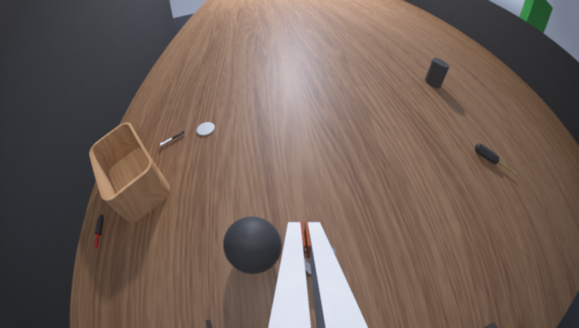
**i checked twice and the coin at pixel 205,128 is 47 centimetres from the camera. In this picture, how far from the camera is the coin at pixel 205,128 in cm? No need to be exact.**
47 centimetres.

